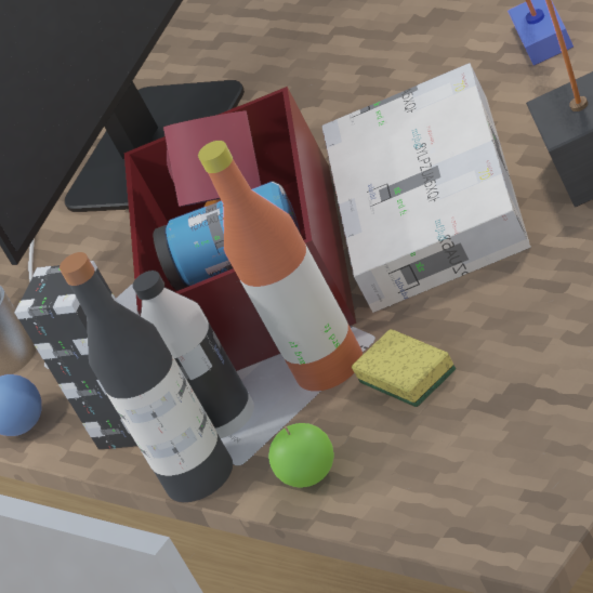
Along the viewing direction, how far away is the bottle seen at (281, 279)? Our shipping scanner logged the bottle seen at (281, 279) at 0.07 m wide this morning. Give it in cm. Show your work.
True span = 7.0 cm (your figure)
Endpoints: (242, 281), (305, 246)
Span in the image = √((305 - 242)² + (281 - 246)²) = 72 px
Focal length ≈ 3280 px
Depth = focal length · true span / span in the image = 3280 · 7.0 / 72 = 318.9 cm
